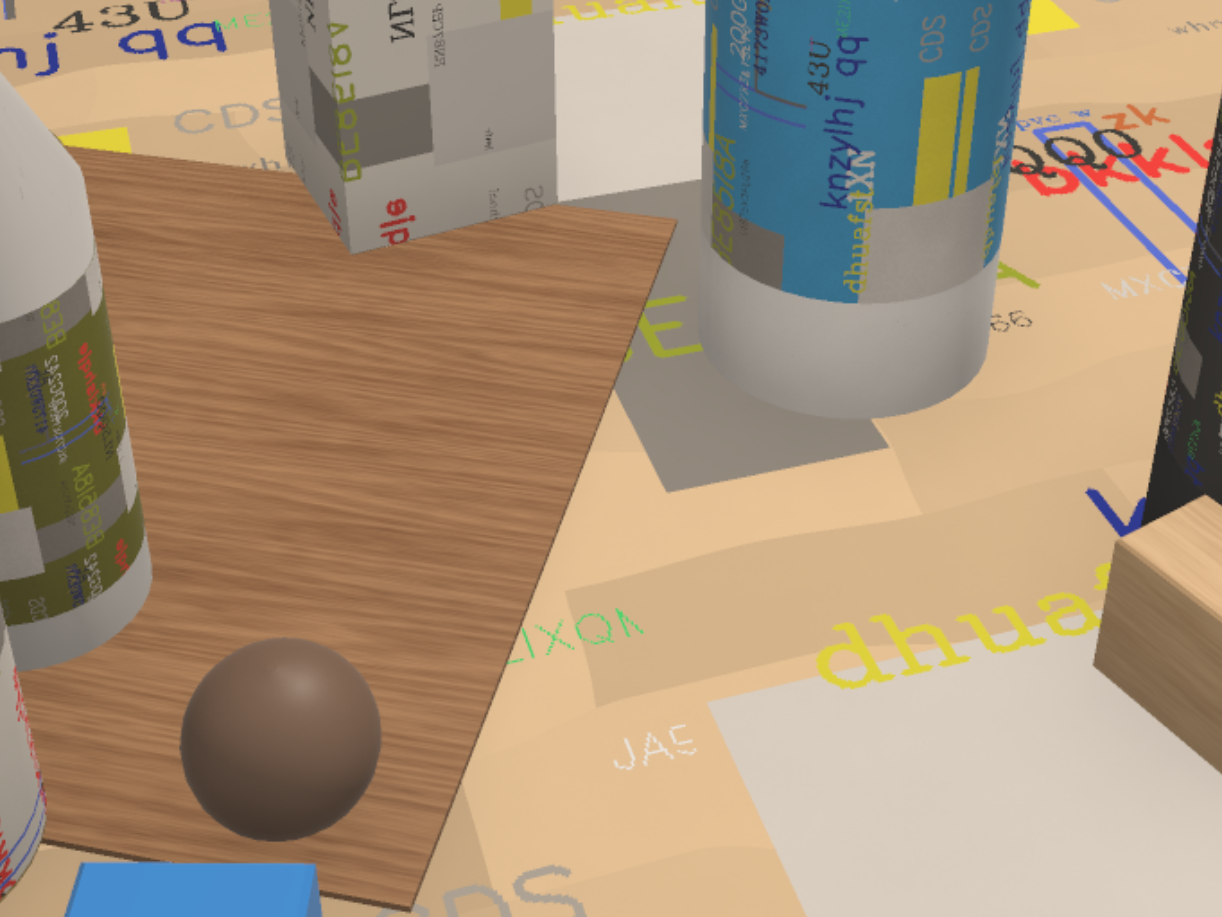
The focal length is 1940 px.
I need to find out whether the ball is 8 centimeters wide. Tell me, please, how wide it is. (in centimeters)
4 centimeters.

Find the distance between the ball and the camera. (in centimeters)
40 centimeters.

